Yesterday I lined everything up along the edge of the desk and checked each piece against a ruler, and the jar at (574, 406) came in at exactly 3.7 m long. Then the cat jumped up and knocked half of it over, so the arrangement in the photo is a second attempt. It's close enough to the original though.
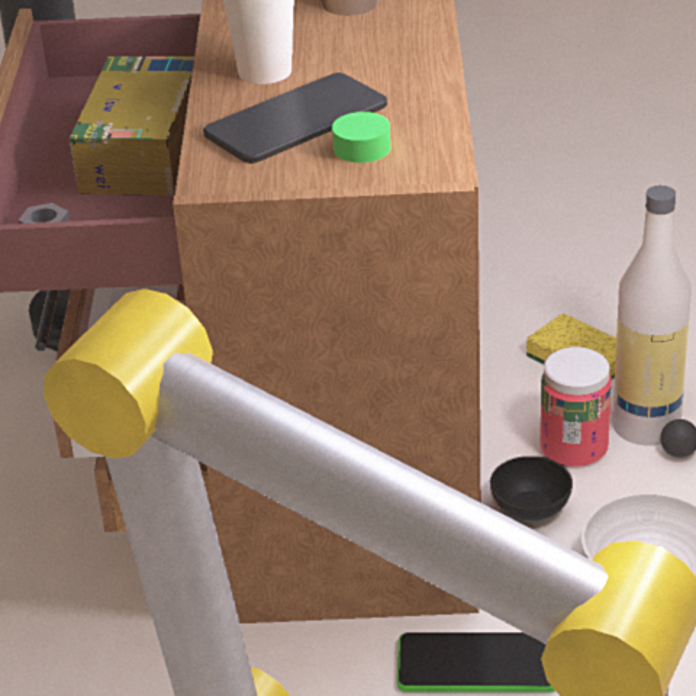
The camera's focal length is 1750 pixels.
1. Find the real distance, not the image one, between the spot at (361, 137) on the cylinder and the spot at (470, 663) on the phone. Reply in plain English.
Estimated: 0.52 m.
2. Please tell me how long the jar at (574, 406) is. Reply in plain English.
Roughly 0.13 m. The 3.7 m figure must have the wrong number or unit.
